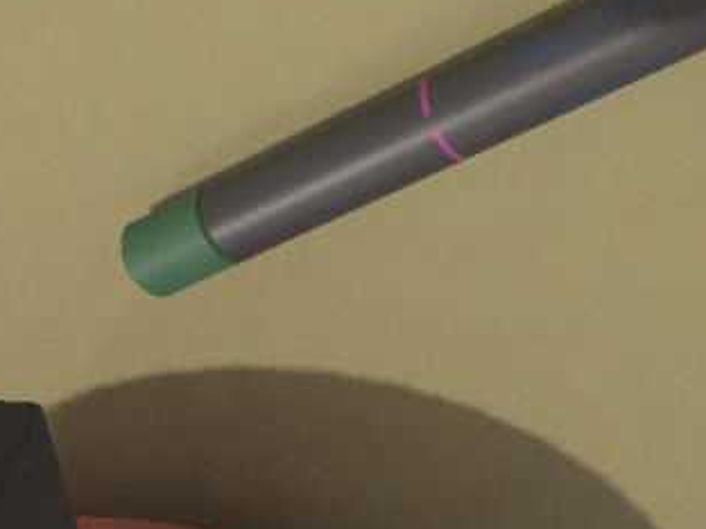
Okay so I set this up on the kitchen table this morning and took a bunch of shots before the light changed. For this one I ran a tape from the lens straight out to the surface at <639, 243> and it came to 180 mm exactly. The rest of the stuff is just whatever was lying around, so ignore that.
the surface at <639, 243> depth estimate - 180 mm.
